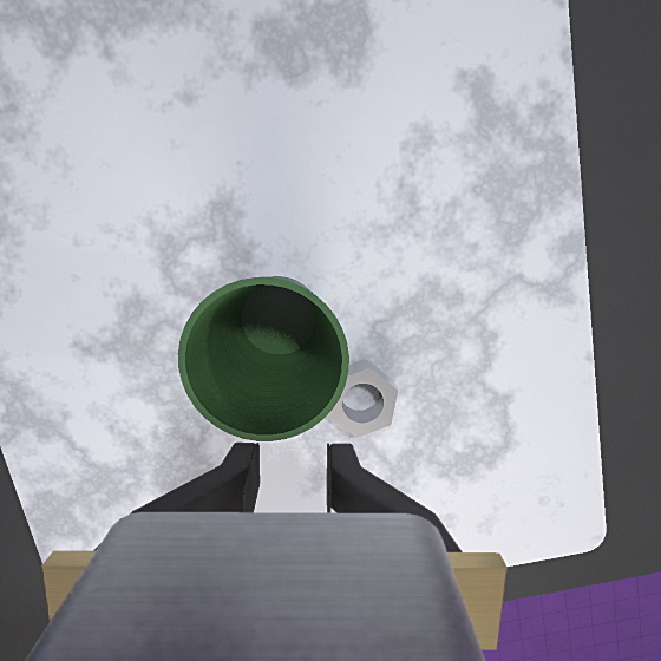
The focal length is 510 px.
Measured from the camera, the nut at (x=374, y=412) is 0.31m away.
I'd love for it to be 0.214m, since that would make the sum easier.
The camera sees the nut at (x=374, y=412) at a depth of 0.31m.
